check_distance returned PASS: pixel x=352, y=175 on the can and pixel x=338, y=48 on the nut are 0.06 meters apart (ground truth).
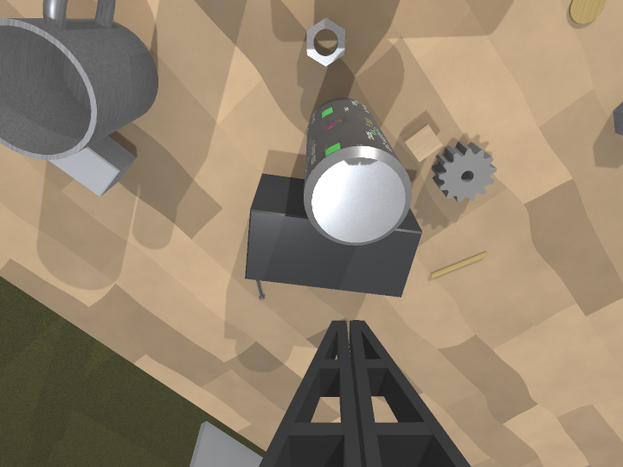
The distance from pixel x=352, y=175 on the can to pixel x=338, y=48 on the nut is 0.06 meters.
